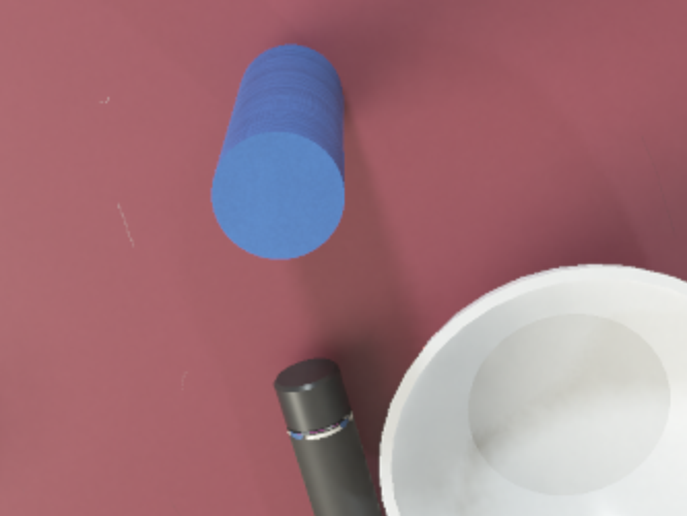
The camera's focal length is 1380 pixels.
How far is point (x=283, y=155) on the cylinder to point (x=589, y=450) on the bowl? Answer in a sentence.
I get 158 millimeters.

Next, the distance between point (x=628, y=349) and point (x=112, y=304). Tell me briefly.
Just about 141 millimeters.

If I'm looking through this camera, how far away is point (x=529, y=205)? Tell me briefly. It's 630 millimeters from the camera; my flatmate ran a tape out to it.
630 millimeters, going by the figure you gave.

